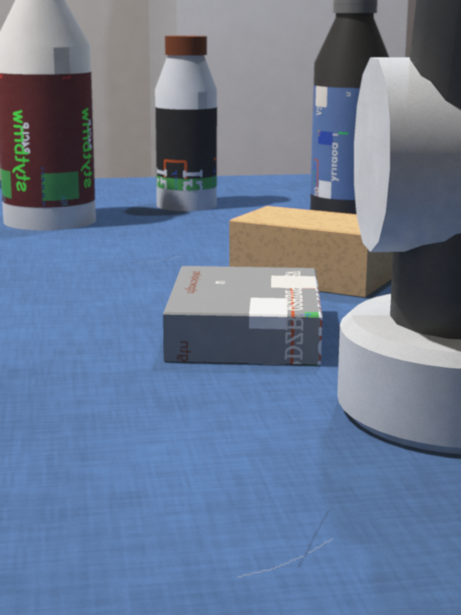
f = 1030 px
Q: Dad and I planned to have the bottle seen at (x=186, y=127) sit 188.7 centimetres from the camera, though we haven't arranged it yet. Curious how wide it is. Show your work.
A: Depth ≈ 73.7 cm
Opposite edges: (155, 123), (216, 123)
Span in the image = 216 - 155 = 61 px
Real span = depth * span in the image / focal length = 73.7 * 61 / 1030 = 4.4 cm
